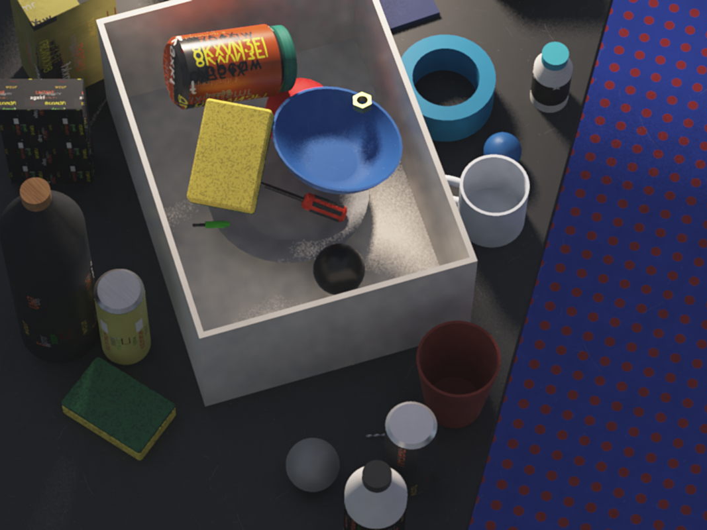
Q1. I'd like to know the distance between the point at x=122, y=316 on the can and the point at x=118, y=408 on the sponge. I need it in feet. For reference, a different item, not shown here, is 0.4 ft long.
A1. 0.4

